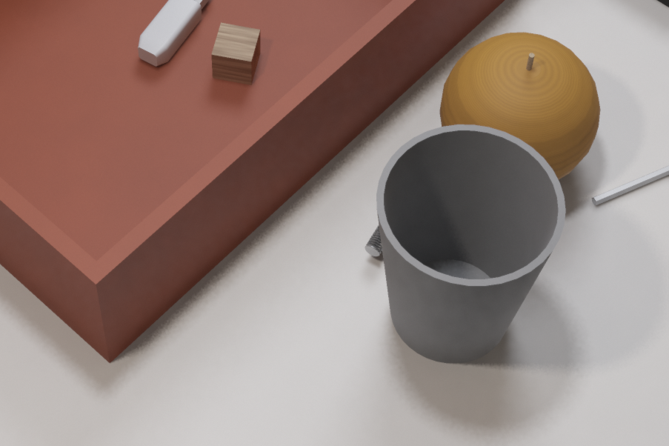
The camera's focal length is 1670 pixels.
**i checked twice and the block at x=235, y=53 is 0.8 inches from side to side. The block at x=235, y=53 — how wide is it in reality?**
0.8 inches.

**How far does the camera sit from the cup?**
26.3 inches.

